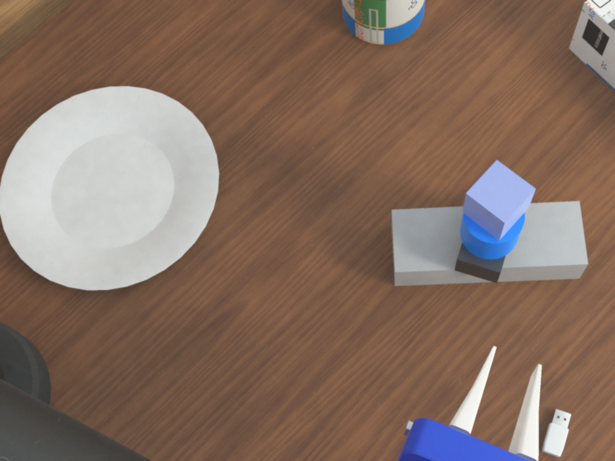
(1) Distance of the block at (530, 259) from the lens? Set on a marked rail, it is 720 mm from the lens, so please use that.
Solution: Along the camera's viewing axis, the block at (530, 259) is 720 mm out.
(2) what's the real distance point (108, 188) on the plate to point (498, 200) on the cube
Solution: The Euclidean distance from point (108, 188) on the plate to point (498, 200) on the cube measures 353 mm.
